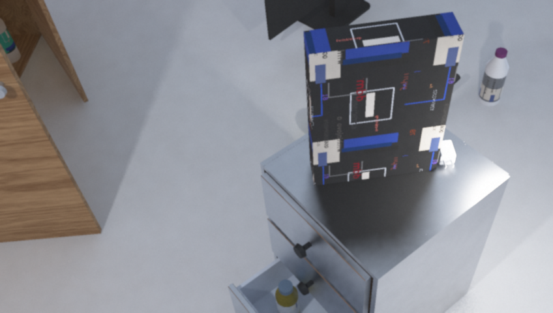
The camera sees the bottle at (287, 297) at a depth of 1.22 m.
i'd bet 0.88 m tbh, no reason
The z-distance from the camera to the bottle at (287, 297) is 1.22 m.
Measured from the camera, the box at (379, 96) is 0.87 m away.
